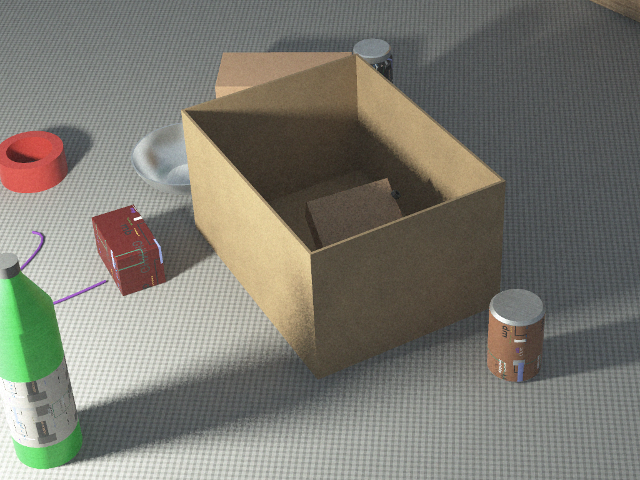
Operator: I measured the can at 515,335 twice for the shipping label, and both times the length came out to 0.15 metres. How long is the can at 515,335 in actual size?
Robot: You said it's 0.15 metres.
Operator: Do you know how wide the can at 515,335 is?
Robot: 0.09 metres
